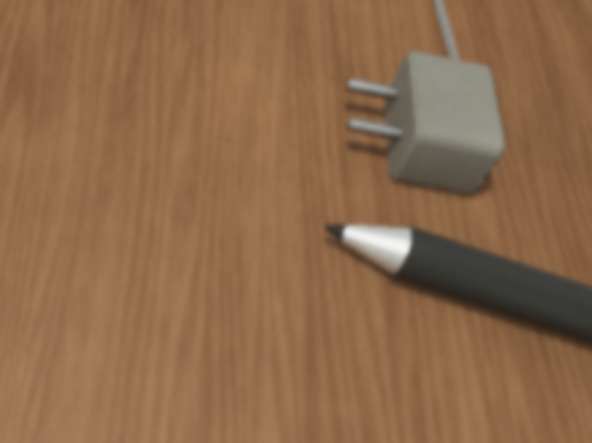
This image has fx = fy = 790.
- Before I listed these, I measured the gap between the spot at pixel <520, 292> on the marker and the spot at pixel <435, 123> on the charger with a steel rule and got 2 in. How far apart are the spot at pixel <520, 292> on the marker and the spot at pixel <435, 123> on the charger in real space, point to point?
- 2 in
